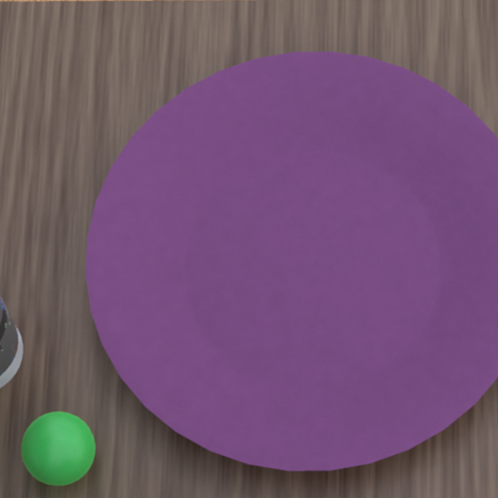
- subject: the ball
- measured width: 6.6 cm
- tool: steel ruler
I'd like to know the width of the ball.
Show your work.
Physical span ~ 6.6 cm (as stated)
There's nothing to calculate: the width is 6.6 cm.
